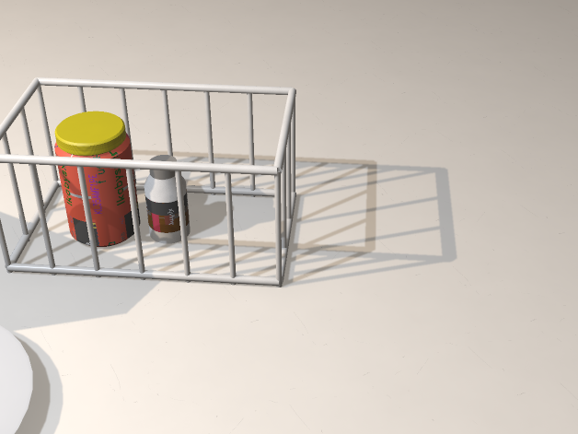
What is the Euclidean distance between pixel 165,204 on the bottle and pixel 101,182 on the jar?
7.1 centimetres
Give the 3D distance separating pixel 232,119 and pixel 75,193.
33.4 centimetres
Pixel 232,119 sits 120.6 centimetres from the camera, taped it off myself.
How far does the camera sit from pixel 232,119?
120.6 centimetres
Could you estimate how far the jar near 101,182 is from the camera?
91.7 centimetres
